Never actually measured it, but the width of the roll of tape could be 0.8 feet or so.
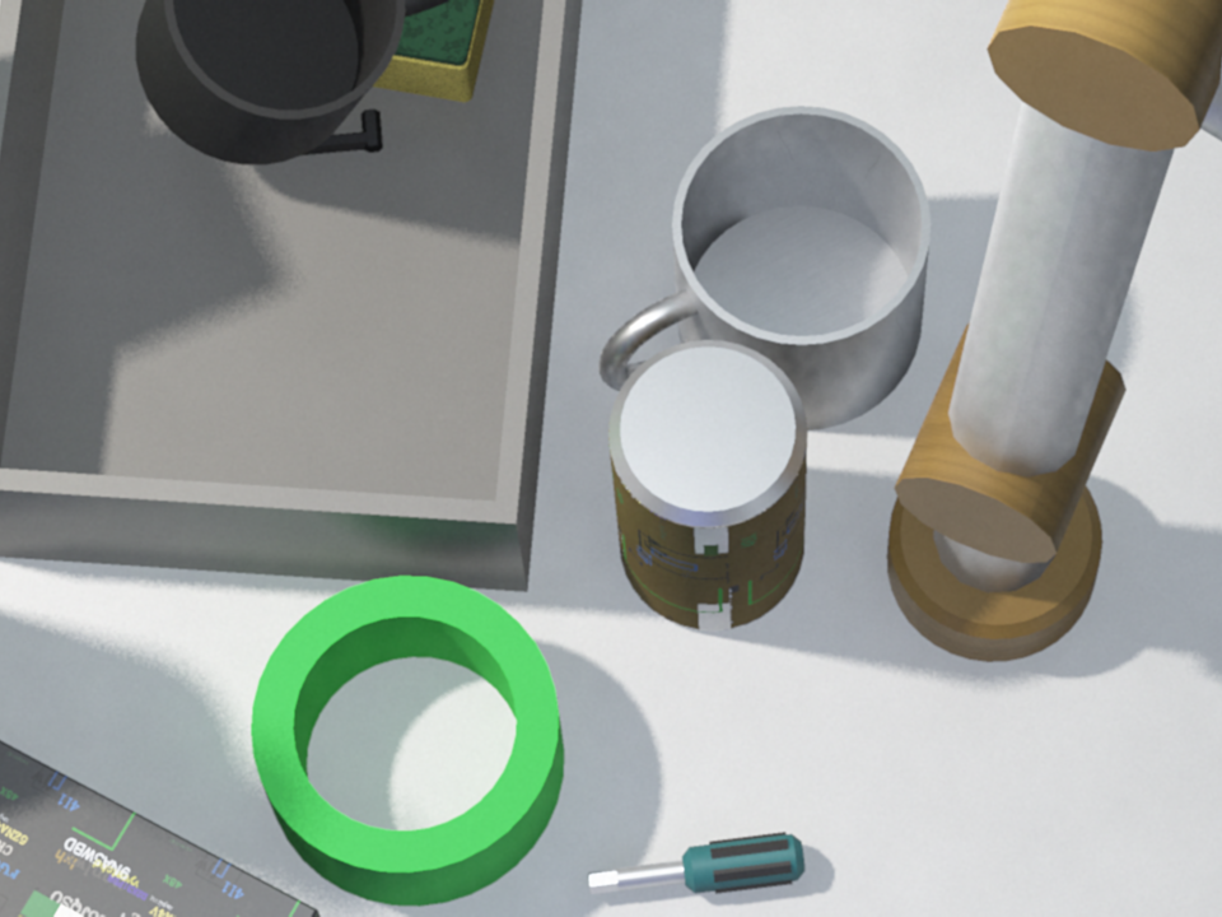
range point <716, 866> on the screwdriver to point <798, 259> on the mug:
0.8 feet
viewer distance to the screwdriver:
4.9 feet
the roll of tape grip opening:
0.3 feet
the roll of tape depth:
5 feet
